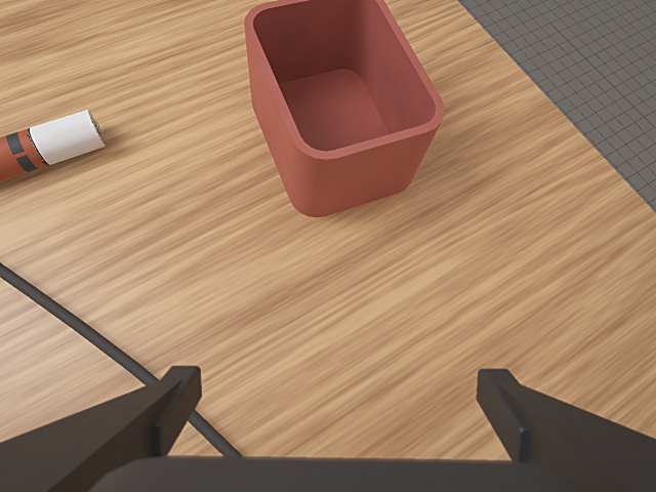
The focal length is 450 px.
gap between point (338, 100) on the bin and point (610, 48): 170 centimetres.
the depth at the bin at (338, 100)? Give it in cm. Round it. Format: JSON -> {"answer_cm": 32}
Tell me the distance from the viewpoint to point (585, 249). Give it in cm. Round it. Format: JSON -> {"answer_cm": 30}
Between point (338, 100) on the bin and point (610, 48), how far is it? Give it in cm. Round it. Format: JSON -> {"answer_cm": 170}
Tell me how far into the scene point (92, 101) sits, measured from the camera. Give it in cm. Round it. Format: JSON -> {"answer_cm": 31}
